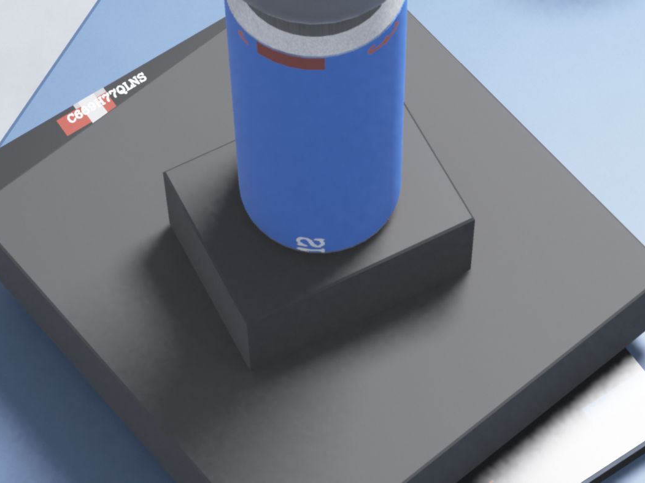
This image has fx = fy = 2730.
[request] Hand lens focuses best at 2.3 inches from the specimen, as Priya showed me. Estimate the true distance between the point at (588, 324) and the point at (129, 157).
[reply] 6.7 inches
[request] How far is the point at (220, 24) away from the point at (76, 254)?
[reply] 5.1 inches
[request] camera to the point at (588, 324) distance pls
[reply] 36.1 inches
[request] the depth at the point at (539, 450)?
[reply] 37 inches
